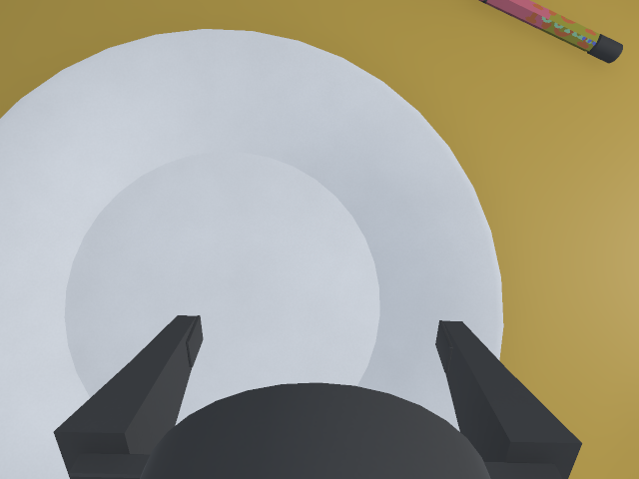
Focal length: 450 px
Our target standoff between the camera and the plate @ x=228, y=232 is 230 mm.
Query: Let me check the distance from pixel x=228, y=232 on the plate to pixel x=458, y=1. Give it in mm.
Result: 162 mm
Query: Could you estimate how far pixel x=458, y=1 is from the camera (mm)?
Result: 225 mm
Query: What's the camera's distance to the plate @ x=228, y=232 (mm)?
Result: 199 mm
